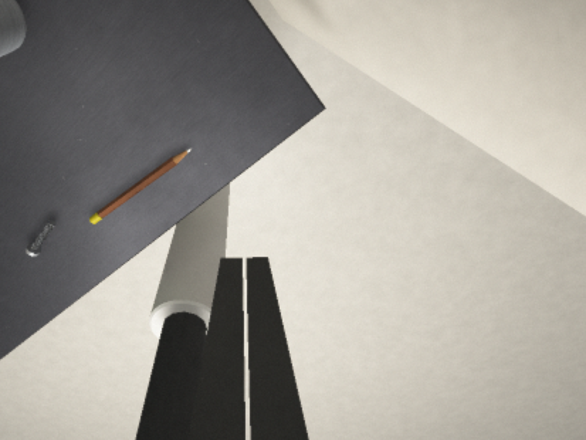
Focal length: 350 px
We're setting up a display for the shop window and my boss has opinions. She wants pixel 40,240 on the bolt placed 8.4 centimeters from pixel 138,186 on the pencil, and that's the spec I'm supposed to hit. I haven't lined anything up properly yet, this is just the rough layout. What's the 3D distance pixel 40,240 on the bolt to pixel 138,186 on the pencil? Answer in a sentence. A straight line from pixel 40,240 on the bolt to pixel 138,186 on the pencil would be 13.3 centimeters long.
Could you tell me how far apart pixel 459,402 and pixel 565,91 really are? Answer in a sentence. The vector from pixel 459,402 to pixel 565,91 has a length of 255.4 centimeters.
